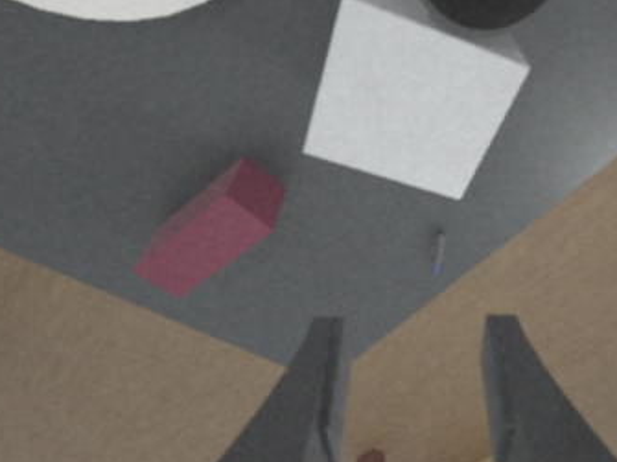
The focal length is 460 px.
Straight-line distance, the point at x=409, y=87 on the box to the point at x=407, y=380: 71.8in.
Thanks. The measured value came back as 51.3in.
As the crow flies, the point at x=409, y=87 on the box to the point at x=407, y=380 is 51.3in.
